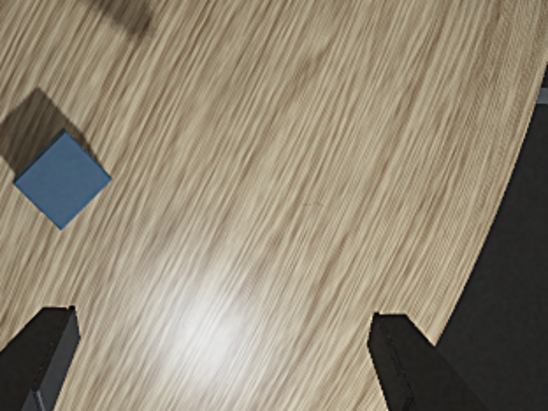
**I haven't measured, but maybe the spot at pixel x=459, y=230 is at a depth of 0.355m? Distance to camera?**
0.303m

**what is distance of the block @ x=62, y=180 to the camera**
0.173m

